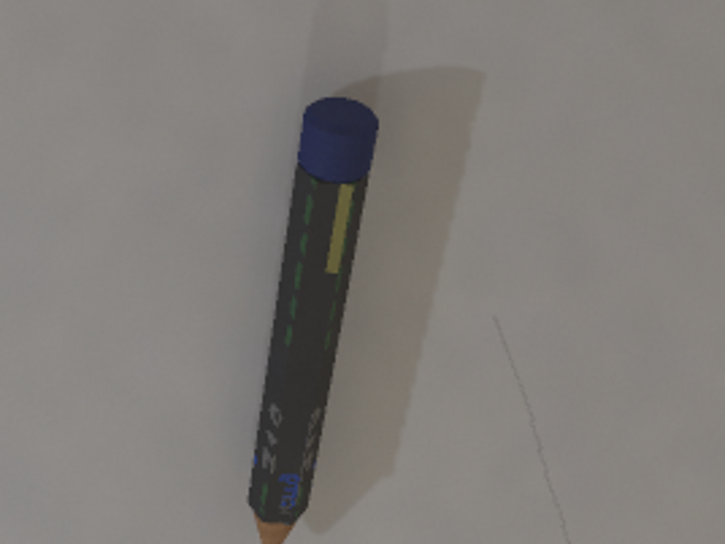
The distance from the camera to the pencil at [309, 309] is 7.7 inches.
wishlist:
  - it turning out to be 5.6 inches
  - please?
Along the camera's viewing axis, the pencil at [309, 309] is 7.7 inches out.
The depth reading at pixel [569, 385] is 8.6 inches.
